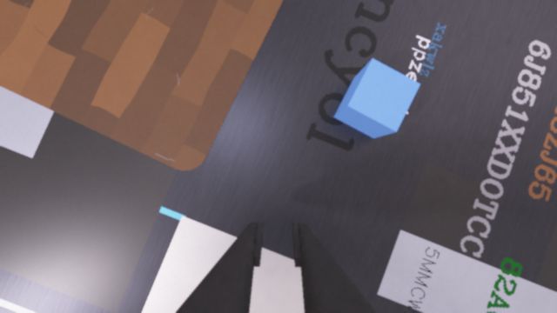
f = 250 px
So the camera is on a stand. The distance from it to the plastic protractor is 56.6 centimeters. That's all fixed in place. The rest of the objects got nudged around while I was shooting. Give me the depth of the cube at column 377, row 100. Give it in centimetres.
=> 11.2 centimeters
